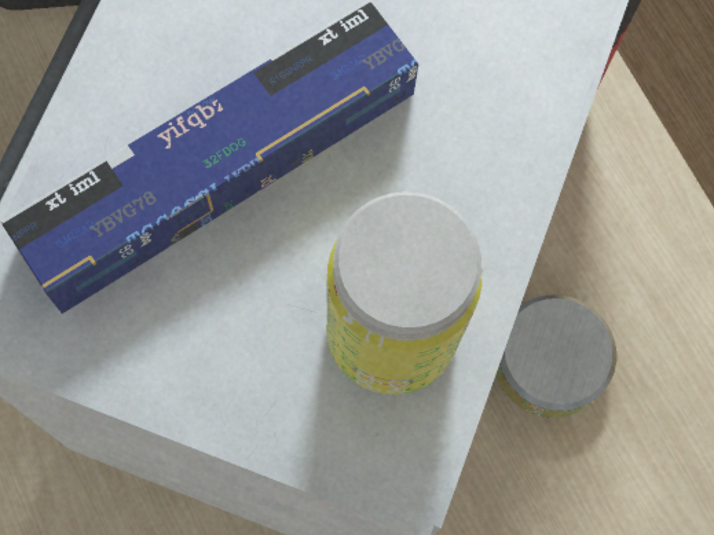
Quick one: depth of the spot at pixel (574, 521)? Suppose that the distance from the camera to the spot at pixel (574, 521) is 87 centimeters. 87 centimeters.
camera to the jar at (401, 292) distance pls 46.9 centimeters.
